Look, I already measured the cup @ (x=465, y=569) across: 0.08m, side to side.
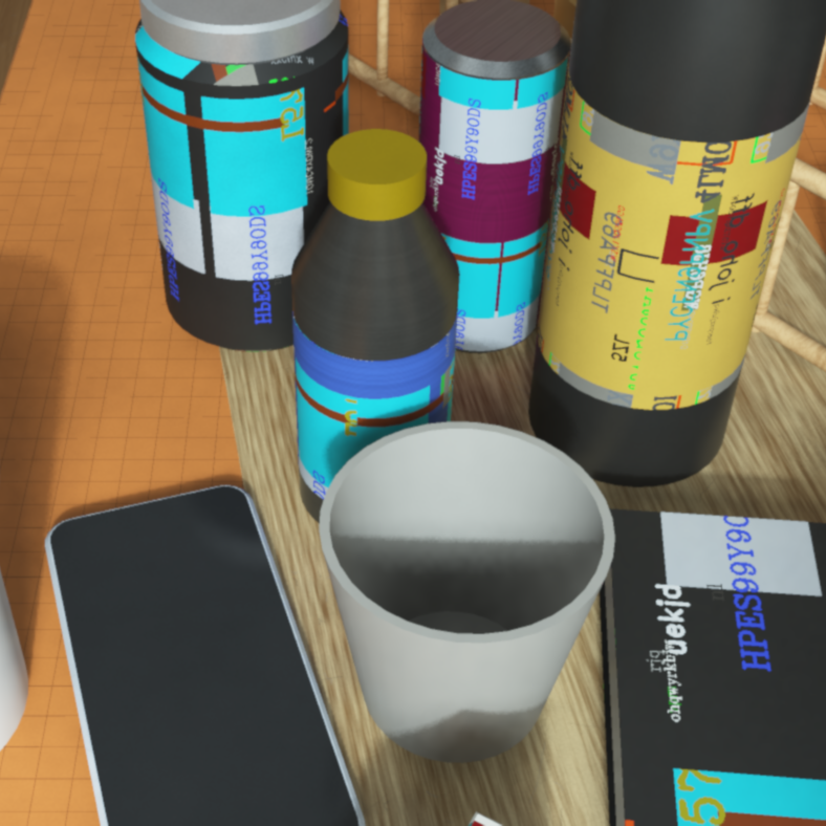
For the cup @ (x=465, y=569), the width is 0.08m.
